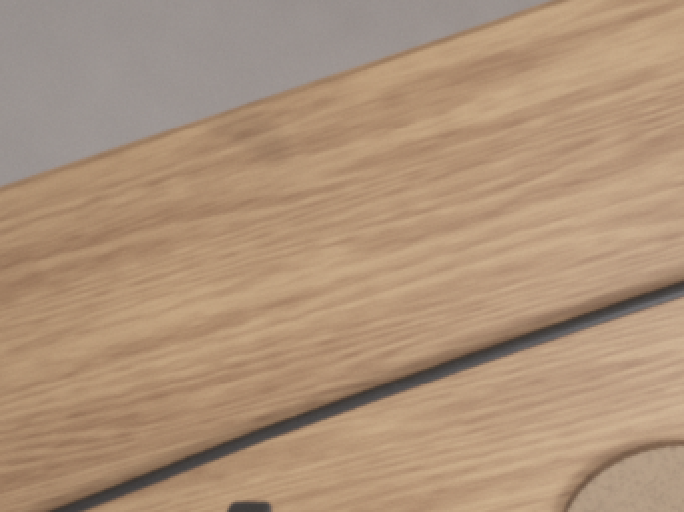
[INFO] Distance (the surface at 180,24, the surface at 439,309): 86 centimetres
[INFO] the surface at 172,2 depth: 89 centimetres
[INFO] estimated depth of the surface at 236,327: 19 centimetres
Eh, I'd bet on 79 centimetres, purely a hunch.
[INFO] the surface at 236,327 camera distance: 19 centimetres
